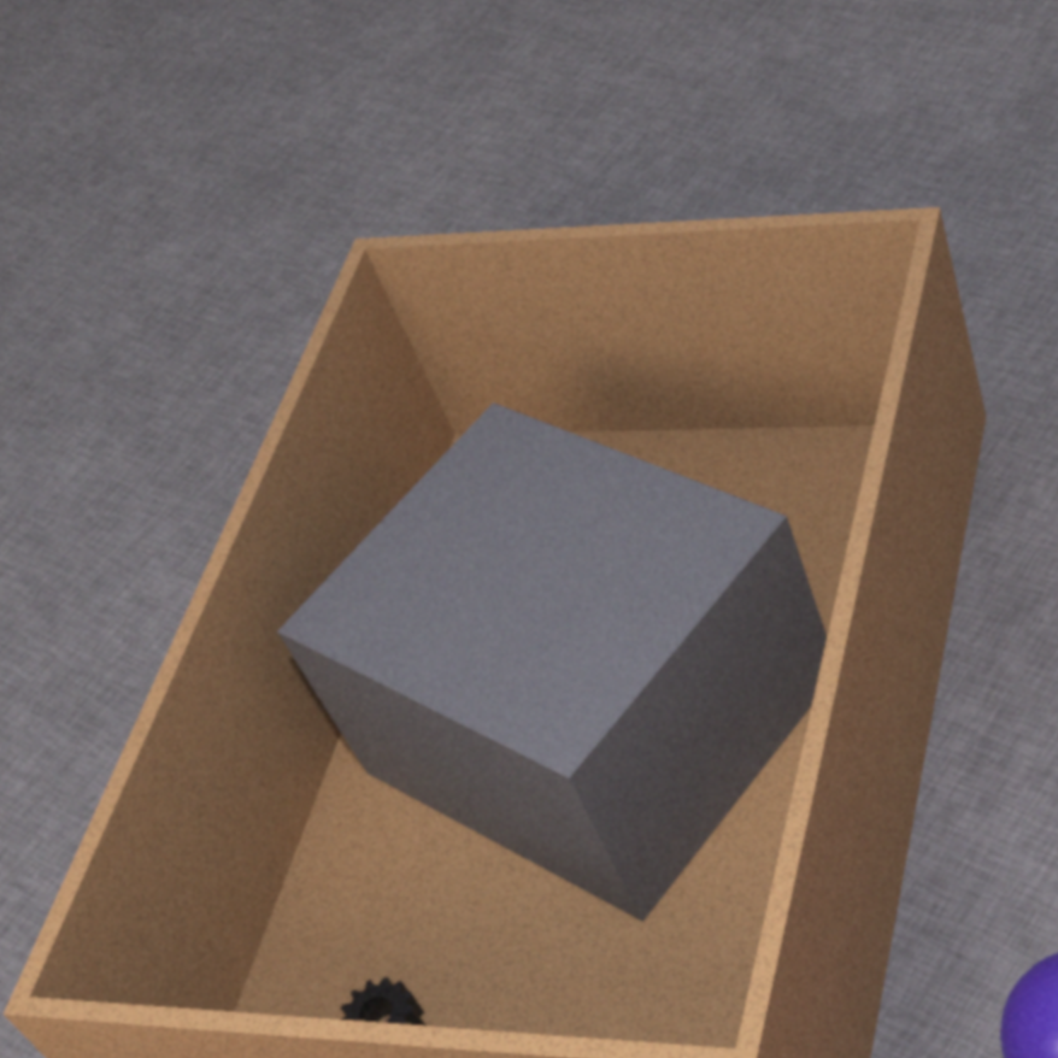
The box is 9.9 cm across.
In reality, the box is 9.9 cm wide.
